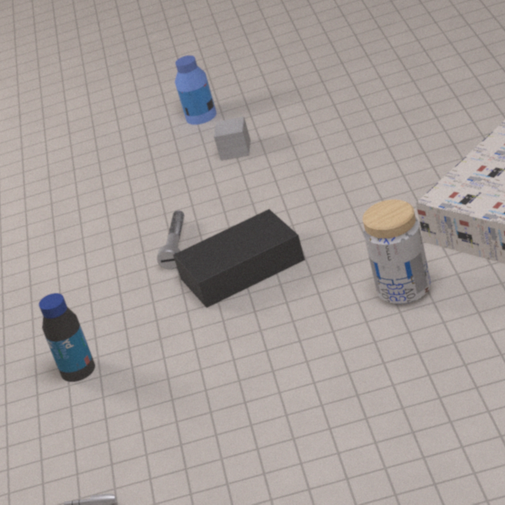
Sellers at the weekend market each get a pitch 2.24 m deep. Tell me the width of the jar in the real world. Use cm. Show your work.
Distance from the camera: about 151.4 cm
Edges: (369, 257), (423, 245)
Size in pixels = sqrt((423 - 369)^2 + (257 - 245)^2) = 55 px
Focal length: about 1380 px
Actual size = distance from the camera * size in pixels / focal length = 151.4 * 55 / 1380 = 6.0 cm
